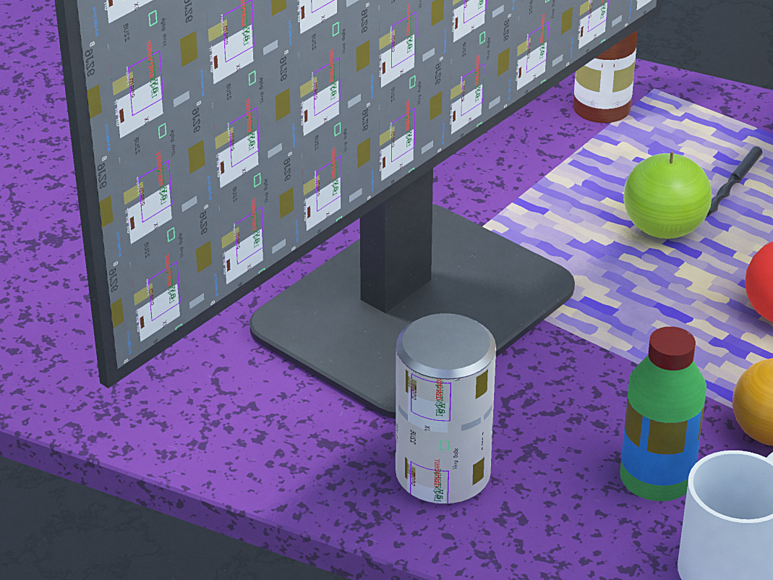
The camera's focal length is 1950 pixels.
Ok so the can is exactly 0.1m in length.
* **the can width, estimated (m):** 0.05
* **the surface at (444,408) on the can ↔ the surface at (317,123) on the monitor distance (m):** 0.16
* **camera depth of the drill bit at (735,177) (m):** 1.23
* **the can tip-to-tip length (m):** 0.1
